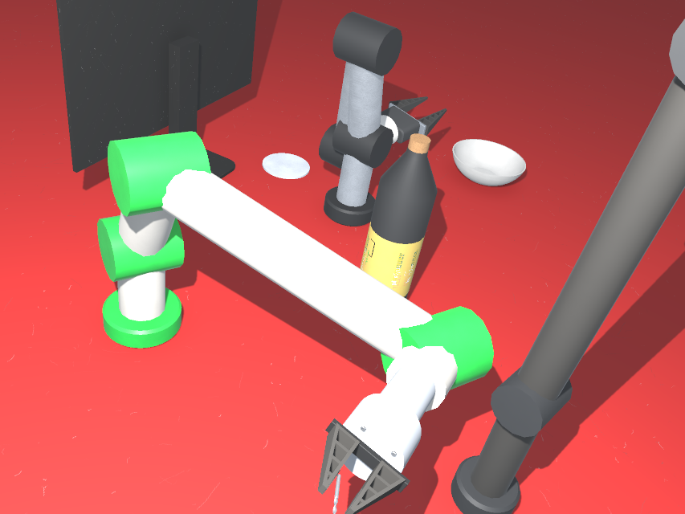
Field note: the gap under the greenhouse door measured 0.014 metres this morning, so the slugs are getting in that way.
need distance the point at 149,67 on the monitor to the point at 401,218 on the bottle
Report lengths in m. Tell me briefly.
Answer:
approx 0.528 metres
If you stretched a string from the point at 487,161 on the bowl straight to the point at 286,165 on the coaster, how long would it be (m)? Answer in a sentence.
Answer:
I get 0.493 metres.
